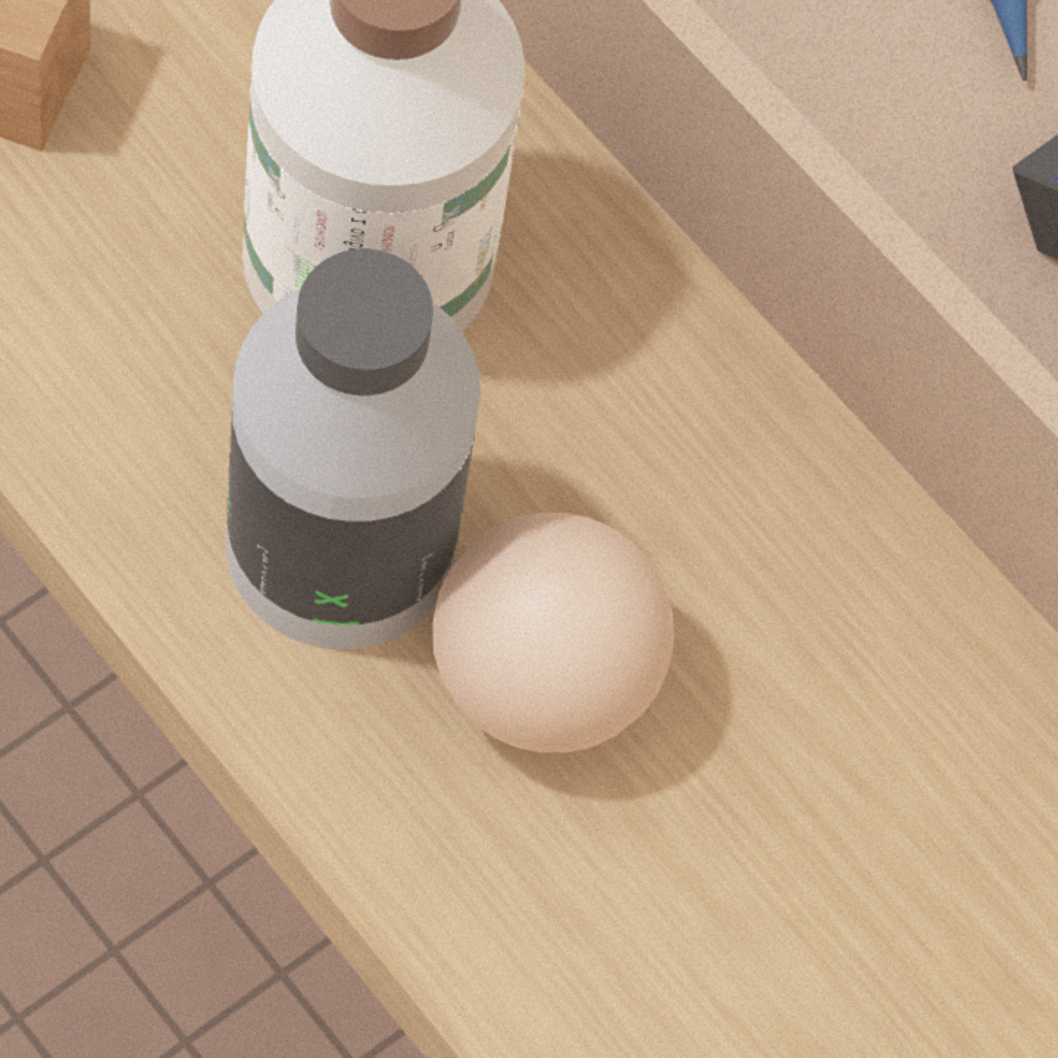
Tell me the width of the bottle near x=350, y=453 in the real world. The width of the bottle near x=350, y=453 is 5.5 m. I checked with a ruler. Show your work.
5.5 m can't be right, so I'll go by the picture.
Distance ≈ 101.9 cm
Edge pixels: (230, 431), (469, 466)
Span in pixels = sqrt((469 - 230)^2 + (466 - 431)^2) = 242 px
Focal length ≈ 4480 px
Physical span = distance * span in pixels / focal length = 101.9 * 242 / 4480 = 5.5 cm
